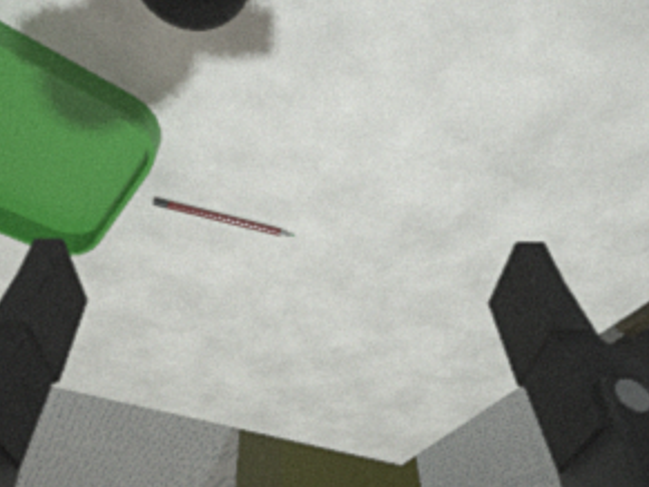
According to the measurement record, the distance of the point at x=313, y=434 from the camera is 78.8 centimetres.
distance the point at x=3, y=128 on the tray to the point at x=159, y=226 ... 15.4 centimetres
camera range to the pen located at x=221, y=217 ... 45 centimetres
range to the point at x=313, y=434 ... 78.8 centimetres
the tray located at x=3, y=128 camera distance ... 37.3 centimetres
